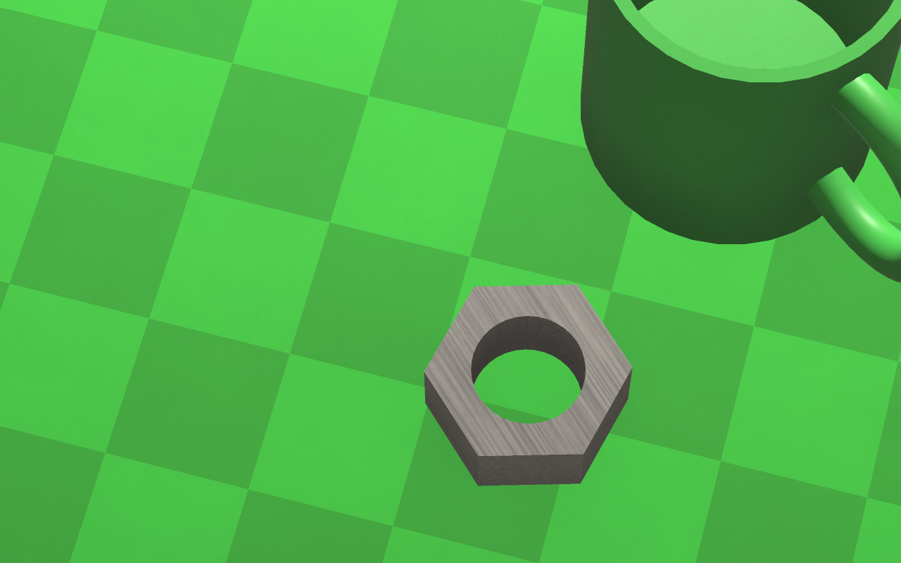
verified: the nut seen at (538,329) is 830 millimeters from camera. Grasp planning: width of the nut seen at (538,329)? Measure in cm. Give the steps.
Distance = 83.0 cm (your figure)
Opposite edges: (425, 387), (629, 383)
Size in pixels = sqrt((629 - 425)^2 + (387 - 383)^2) = 204 px
Focal length ≈ 3060 px
Real size = distance * size in pixels / focal length = 83.0 * 204 / 3060 = 5.5 cm
